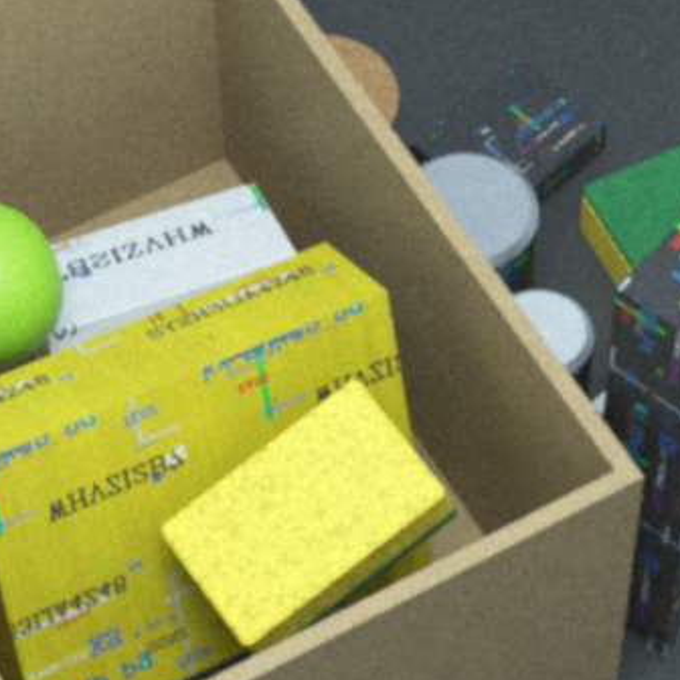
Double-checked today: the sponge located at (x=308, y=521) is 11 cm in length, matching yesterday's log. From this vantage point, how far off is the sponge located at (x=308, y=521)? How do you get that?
Real span ~ 11.0 cm (from the question)
Edge pixels: (209, 597), (408, 444)
Span in pixels = sqrt((408 - 209)**2 + (597 - 444)**2) = 251 px
Focal length ~ 3180 px
Depth = focal length * real span / span in pixels = 3180 * 11.0 / 251 = 139.4 cm
